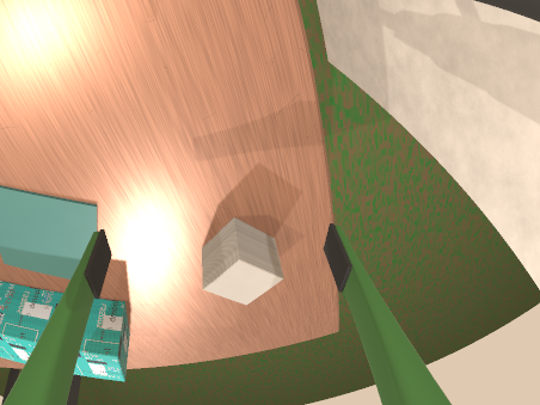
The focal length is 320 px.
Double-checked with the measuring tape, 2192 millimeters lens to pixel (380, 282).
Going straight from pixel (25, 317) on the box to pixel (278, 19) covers 316 millimeters.
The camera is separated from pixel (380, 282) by 2192 millimeters.
